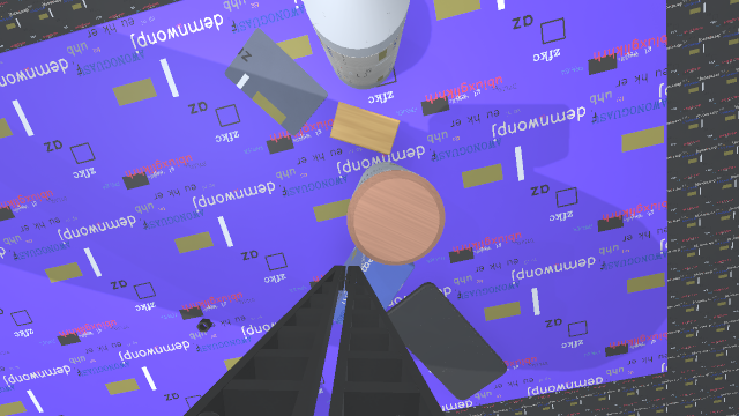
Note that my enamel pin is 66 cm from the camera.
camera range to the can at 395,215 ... 13.5 cm.
